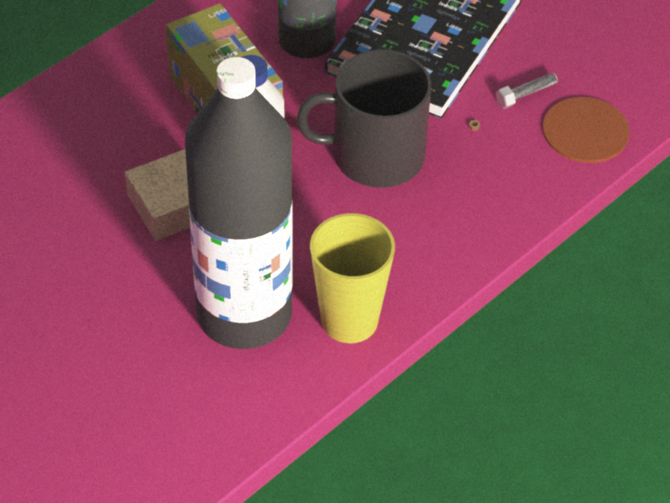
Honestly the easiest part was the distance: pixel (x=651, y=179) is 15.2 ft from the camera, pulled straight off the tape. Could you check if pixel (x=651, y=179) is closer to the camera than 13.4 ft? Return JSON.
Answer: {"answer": false}
